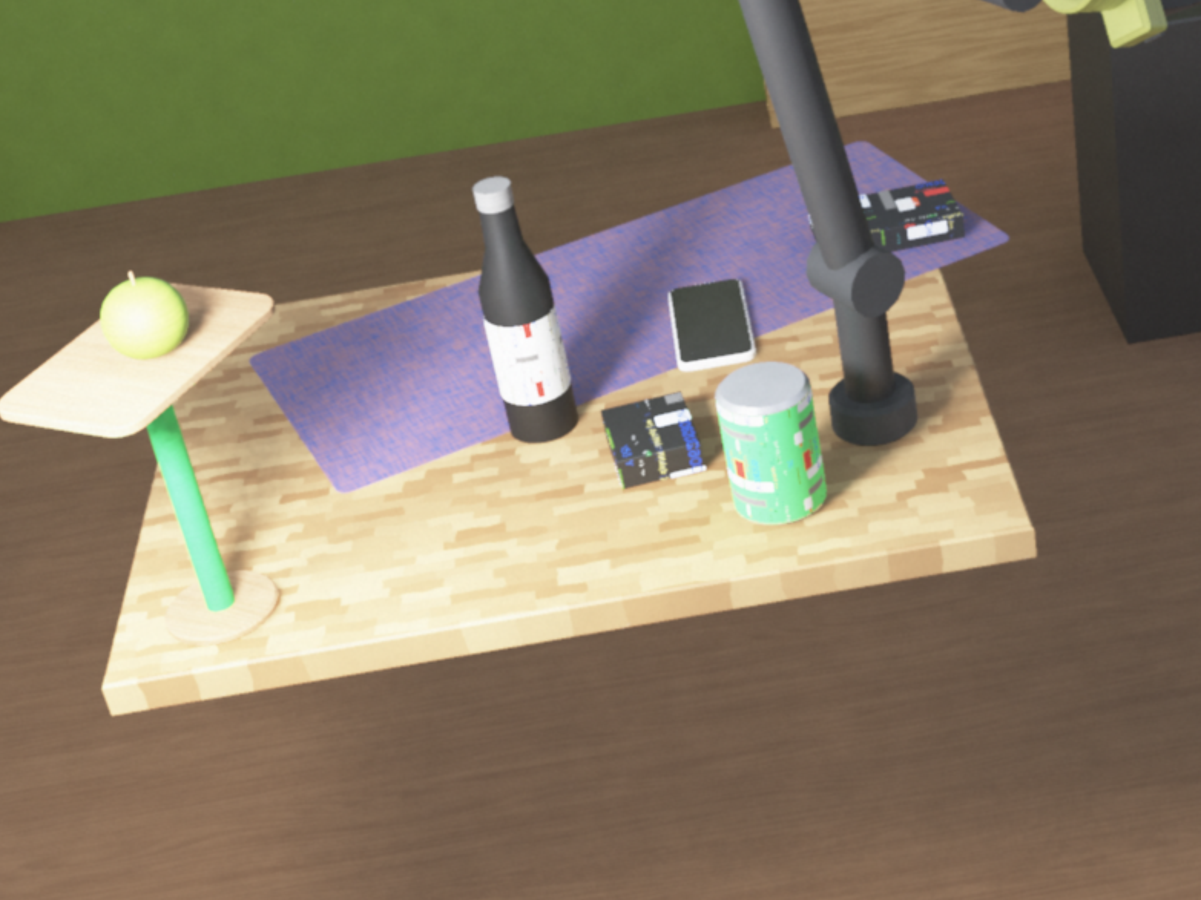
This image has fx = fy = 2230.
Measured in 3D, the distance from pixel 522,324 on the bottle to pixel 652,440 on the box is 14 centimeters.
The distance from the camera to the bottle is 183 centimeters.
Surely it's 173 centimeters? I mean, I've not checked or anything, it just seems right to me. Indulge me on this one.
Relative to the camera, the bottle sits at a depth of 183 centimeters.
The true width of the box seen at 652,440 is 7 centimeters.
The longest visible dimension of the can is 13 centimeters.
